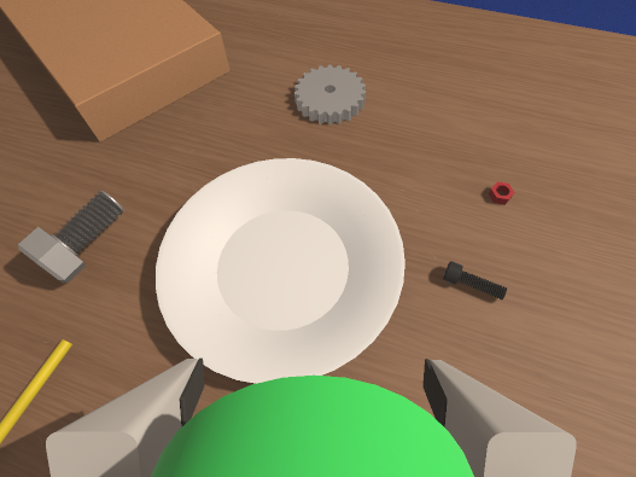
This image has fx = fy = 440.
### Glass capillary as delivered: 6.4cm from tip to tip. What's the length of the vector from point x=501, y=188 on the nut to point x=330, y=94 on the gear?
14cm

